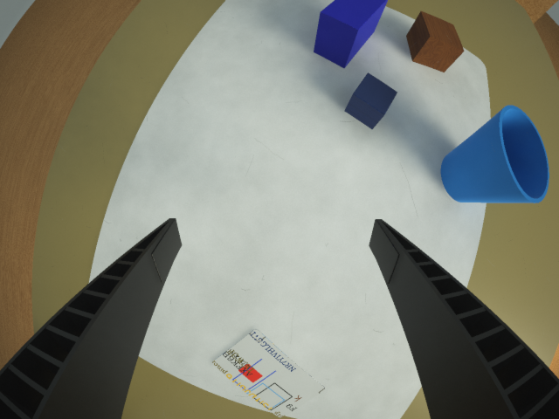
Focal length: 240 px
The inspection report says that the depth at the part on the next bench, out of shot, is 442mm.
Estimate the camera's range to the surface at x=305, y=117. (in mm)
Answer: 188
